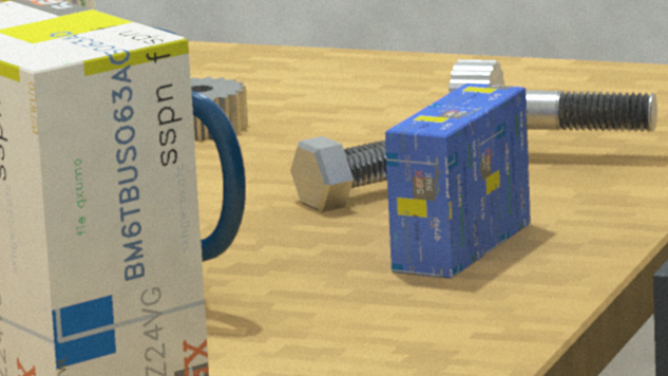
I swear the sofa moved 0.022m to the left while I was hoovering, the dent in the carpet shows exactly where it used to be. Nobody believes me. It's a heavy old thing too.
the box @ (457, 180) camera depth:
1.59m.
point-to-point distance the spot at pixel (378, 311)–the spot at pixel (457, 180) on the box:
0.07m.
